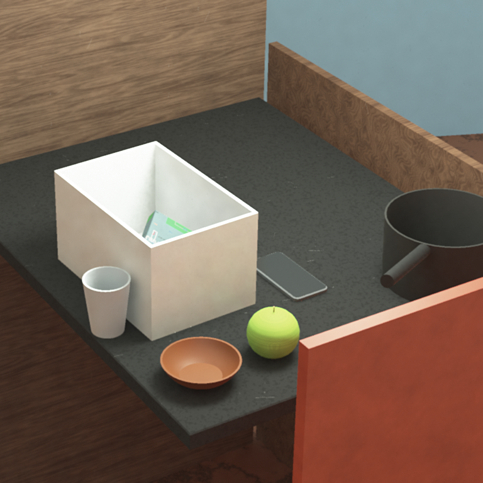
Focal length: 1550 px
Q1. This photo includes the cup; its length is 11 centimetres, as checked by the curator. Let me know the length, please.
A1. 11 centimetres

